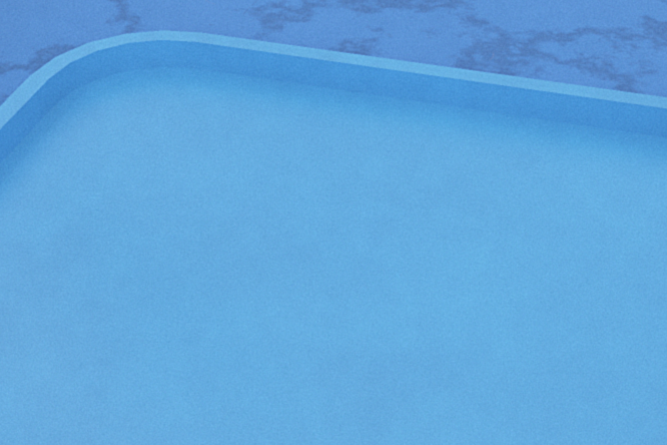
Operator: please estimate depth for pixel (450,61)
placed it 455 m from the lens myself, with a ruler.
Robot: About 455 millimeters, going by the photo. Is 455 m a typo?
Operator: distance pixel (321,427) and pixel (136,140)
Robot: 145 millimeters
